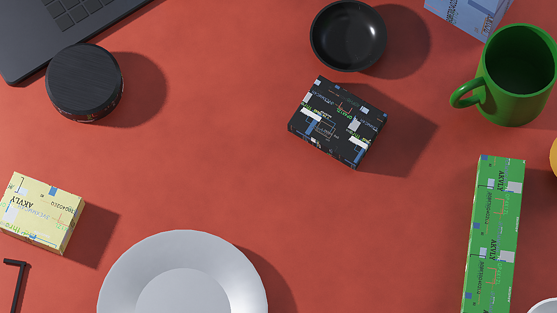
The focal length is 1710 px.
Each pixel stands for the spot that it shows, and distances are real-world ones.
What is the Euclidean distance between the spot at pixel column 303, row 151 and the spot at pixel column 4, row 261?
roughly 0.35 m

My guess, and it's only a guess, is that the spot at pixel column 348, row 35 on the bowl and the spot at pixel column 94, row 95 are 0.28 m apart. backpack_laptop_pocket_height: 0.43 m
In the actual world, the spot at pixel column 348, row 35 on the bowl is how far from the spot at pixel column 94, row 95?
roughly 0.3 m

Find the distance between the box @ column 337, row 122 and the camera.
roughly 1.89 m

